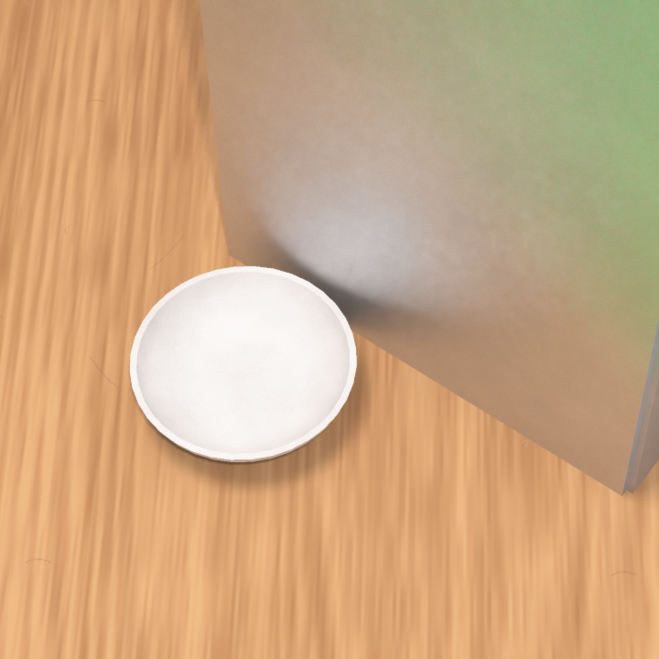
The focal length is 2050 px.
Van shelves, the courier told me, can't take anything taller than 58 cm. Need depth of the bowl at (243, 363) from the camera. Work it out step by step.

Actual size ≈ 10.3 cm
Opposite edges: (130, 364), (355, 364)
Size in pixels = 355 − 130 = 225 px
Depth = focal length × actual size ÷ size in pixels = 2050 × 10.3 ÷ 225 = 93.8 cm
